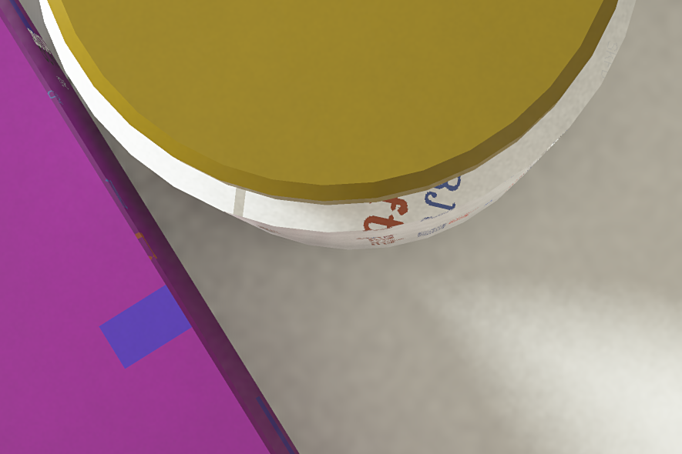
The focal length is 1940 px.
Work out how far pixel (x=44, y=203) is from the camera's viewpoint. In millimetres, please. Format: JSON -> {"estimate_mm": 342}
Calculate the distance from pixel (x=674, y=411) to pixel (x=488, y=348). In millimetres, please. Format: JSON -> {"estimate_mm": 38}
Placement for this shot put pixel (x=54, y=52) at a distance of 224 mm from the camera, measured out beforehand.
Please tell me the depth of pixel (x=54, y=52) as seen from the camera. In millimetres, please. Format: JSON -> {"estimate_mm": 224}
